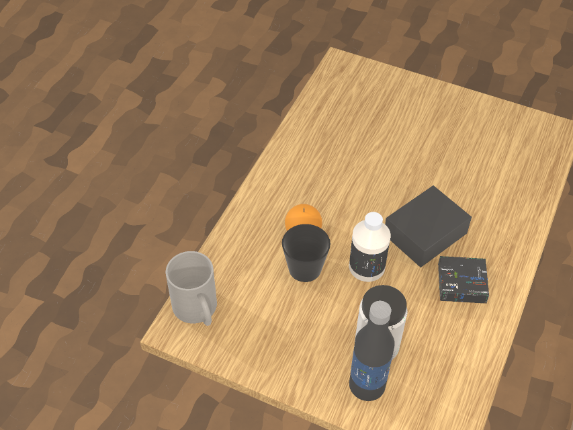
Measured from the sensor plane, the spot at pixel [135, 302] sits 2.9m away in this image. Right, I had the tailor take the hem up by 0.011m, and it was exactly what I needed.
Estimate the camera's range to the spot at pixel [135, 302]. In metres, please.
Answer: 2.9m.
